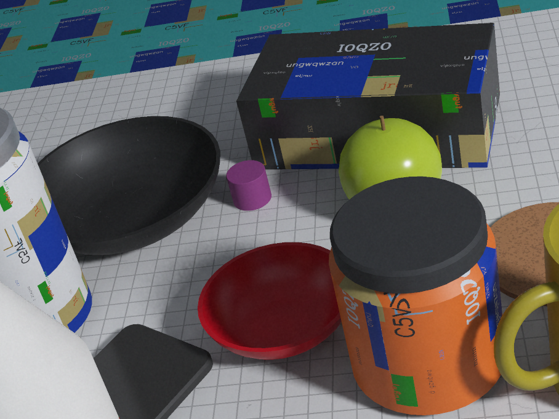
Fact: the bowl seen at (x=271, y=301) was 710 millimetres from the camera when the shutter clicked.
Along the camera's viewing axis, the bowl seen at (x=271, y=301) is 710 millimetres out.
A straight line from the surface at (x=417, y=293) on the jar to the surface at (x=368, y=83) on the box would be 271 millimetres long.
